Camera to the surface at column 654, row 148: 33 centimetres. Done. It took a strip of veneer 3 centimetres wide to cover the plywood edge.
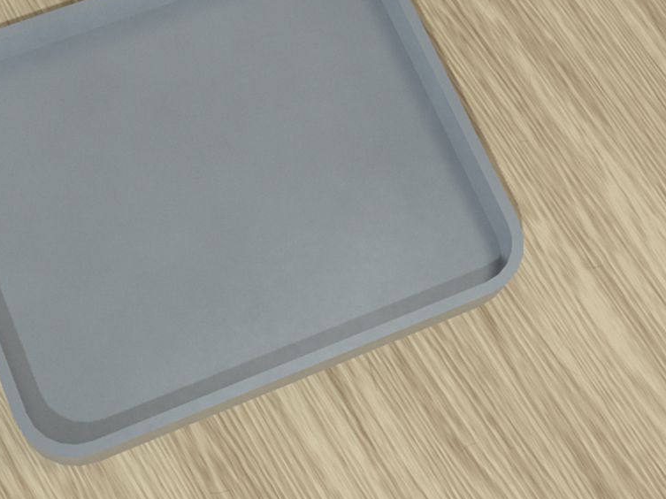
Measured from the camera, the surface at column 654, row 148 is 33 centimetres away.
